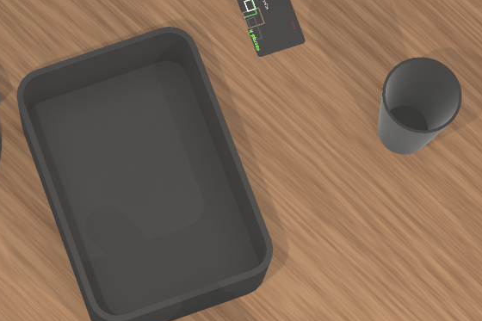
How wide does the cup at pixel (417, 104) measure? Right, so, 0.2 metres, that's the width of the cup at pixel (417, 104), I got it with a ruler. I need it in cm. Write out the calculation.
Actual size ≈ 20.0 cm (your figure)
No estimate is needed, so the answer is 20.0 cm.
